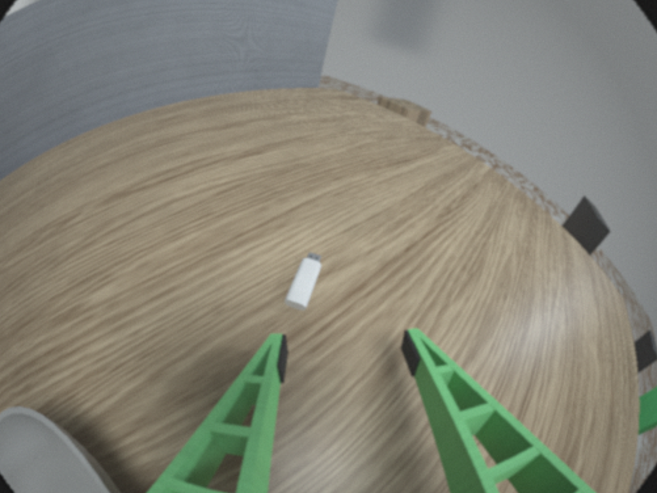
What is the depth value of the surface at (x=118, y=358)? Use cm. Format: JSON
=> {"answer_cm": 8.1}
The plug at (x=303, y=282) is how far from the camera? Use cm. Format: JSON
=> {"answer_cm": 13.1}
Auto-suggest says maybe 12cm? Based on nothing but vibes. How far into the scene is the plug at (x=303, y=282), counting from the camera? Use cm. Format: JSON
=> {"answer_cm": 13.1}
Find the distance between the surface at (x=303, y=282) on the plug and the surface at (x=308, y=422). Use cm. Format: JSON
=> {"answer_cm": 7.2}
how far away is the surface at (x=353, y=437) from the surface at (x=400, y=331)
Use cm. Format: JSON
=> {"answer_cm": 6.4}
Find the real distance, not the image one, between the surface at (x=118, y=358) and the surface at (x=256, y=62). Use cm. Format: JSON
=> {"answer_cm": 61.9}
